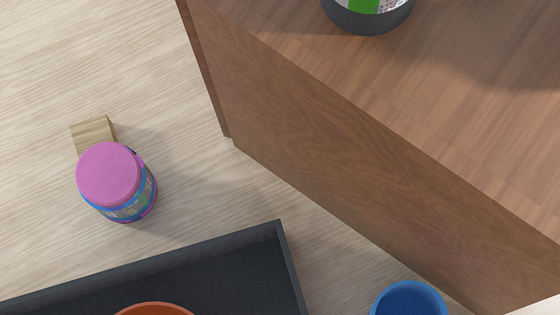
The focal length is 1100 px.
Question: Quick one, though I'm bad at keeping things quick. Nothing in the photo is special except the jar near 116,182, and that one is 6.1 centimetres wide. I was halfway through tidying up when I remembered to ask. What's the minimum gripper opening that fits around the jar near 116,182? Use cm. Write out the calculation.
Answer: True span ≈ 6.1 cm (your figure)
No estimate is needed, so the answer is 6.1 cm.
